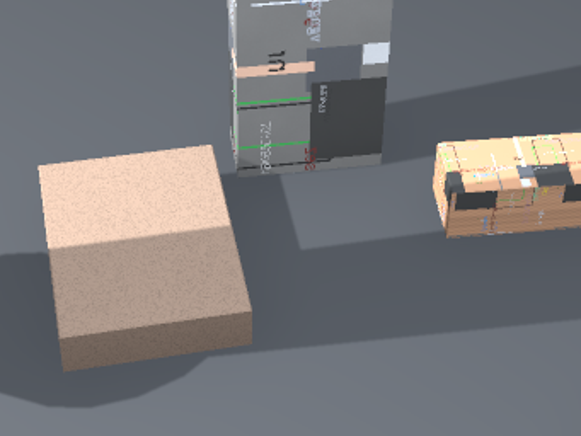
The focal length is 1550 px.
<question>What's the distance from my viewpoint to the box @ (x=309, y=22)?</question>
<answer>83.2 centimetres</answer>
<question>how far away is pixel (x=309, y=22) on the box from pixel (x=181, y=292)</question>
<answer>16 centimetres</answer>
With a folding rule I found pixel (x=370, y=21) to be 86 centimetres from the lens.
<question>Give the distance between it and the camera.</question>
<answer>86 centimetres</answer>
